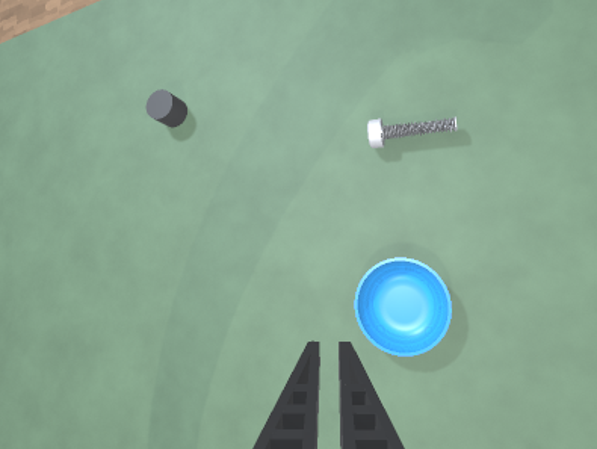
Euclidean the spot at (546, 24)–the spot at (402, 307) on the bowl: 32.9 cm
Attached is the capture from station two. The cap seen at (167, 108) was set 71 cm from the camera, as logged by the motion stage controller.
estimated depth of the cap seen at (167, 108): 71 cm
